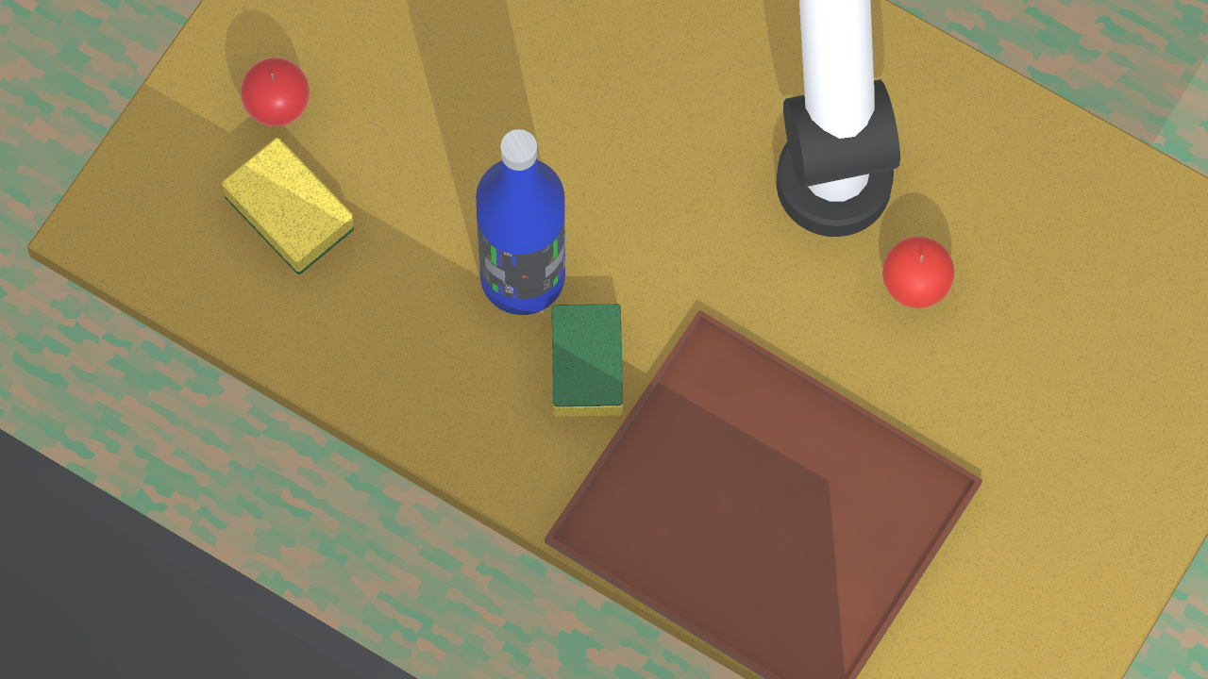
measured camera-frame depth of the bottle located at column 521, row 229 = 3.66 m.
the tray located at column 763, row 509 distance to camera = 3.78 m.
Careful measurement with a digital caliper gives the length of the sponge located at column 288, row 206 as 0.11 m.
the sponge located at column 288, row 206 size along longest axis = 0.11 m.
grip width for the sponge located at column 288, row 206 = 0.07 m.
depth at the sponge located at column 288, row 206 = 3.85 m.
